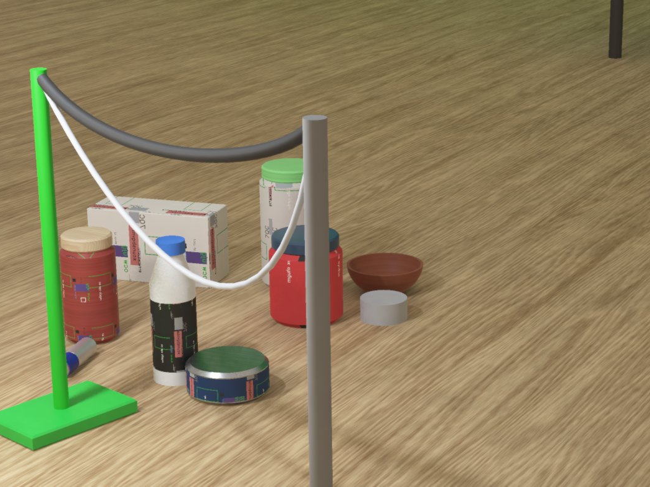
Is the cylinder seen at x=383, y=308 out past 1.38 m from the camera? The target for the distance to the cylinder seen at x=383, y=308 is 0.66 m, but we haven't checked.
Yes.
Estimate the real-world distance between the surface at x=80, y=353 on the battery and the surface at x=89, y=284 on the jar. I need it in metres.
0.09
